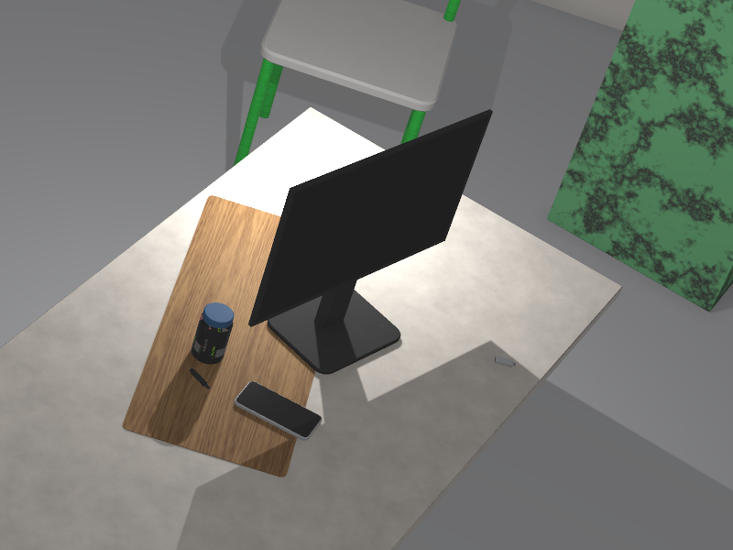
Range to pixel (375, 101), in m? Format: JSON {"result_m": 5.84}
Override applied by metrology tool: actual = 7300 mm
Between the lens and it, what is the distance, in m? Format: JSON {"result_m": 7.3}
